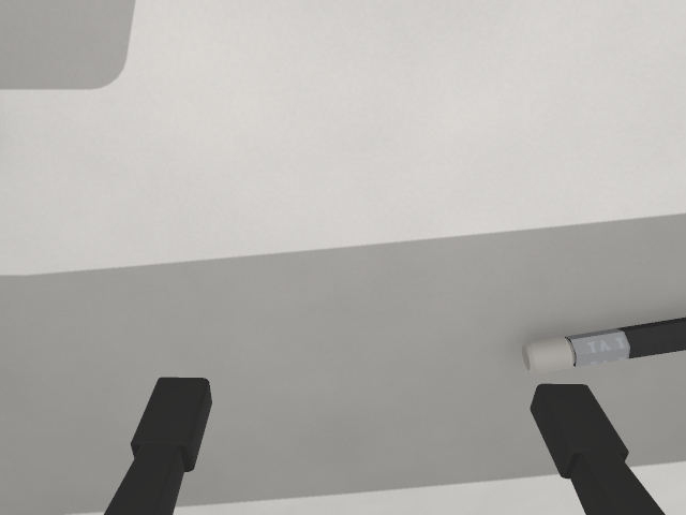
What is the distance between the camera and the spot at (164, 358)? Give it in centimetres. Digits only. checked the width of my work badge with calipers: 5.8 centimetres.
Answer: 13.8
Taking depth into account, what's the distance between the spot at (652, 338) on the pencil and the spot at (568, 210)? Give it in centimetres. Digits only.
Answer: 4.4
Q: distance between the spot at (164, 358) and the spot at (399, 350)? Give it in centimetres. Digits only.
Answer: 6.7
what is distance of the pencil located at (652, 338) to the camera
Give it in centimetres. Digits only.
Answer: 13
